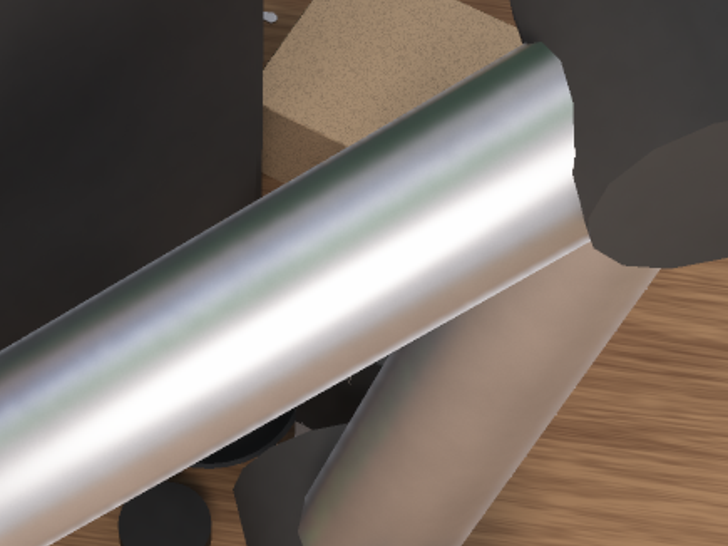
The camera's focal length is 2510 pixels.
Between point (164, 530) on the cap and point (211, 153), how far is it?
~20.9 cm
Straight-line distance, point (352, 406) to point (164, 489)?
I'd say 13.7 cm.
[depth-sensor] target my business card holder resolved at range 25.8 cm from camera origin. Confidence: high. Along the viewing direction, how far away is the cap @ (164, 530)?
About 135.9 cm from the camera.
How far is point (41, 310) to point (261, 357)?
The distance is about 46.9 cm.
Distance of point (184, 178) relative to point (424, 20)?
approx 18.5 cm
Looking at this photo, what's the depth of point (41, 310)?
Roughly 137.5 cm from the viewpoint.
